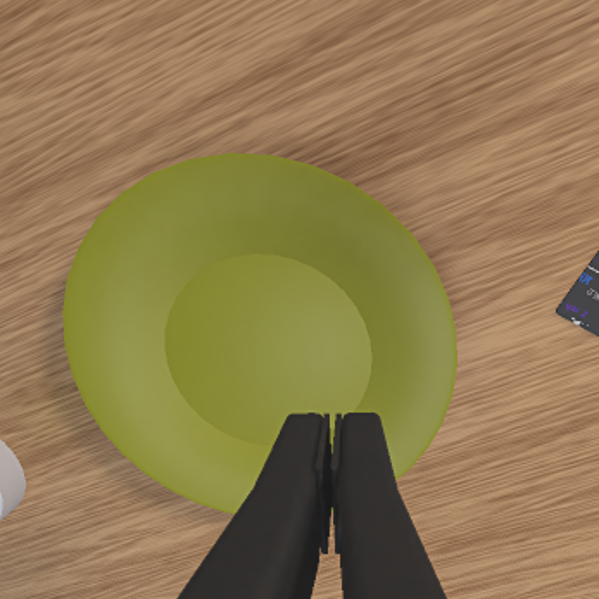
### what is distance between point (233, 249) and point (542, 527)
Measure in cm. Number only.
27.5

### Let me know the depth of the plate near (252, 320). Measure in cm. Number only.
20.7

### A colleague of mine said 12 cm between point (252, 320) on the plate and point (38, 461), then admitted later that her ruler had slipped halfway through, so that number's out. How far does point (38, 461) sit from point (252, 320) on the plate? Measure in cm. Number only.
18.9

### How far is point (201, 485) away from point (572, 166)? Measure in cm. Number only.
27.5

